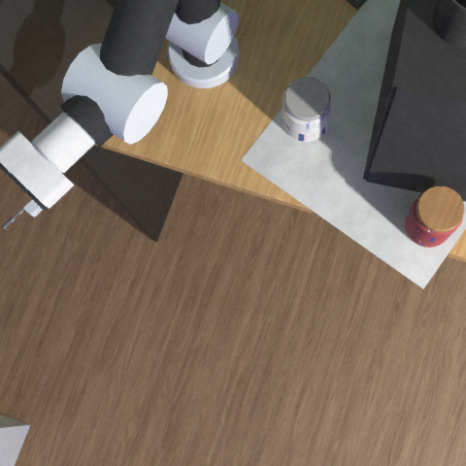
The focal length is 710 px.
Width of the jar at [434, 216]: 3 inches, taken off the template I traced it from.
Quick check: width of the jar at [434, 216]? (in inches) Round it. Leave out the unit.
3
